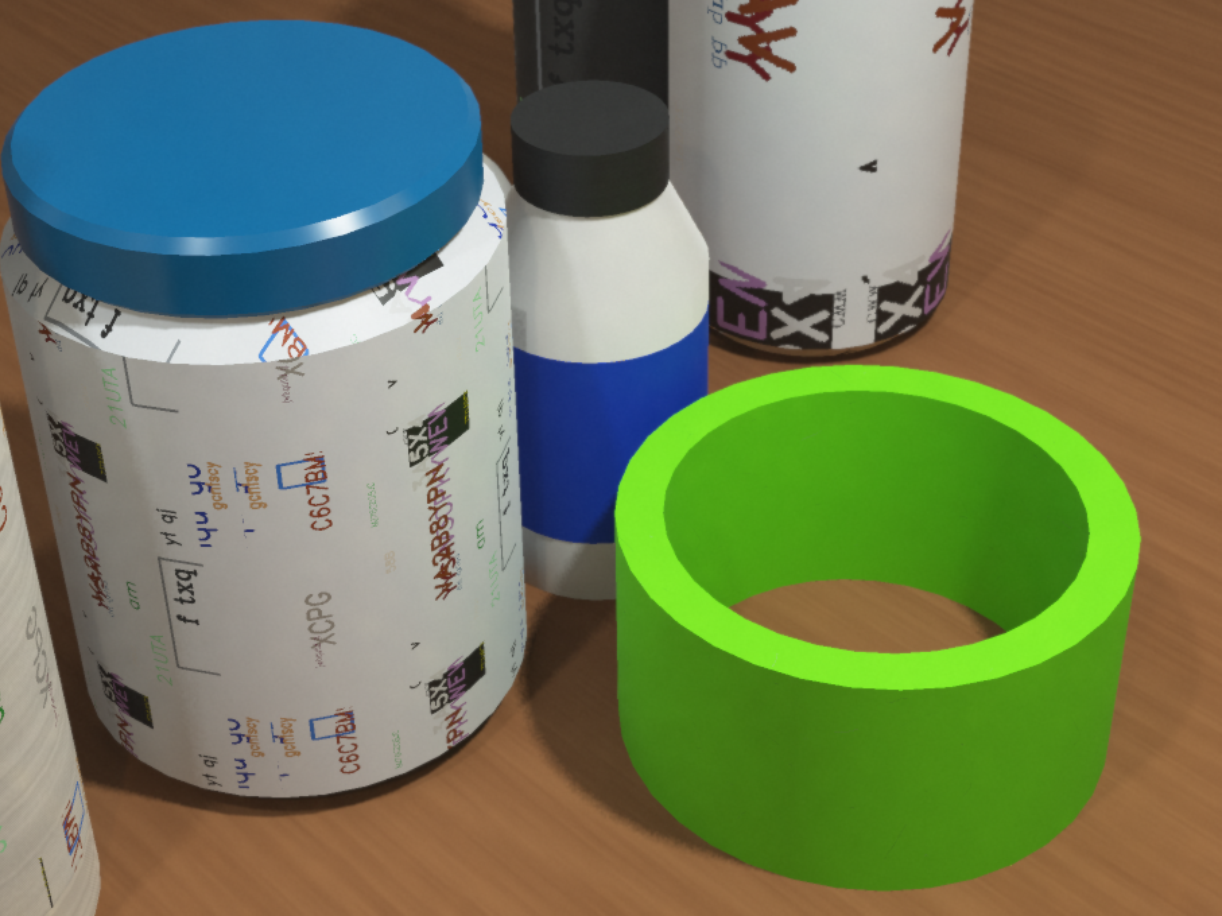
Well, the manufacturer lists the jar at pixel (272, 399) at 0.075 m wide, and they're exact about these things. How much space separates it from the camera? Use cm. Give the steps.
True size = 7.5 cm (as stated)
Edges: (32, 423), (513, 393)
Size in pixels = √((513 - 32)² + (423 - 393)²) = 482 px
Focal length ≈ 2170 px
Distance from the camera = focal length × true size / size in pixels = 2170 × 7.5 / 482 = 33.8 cm
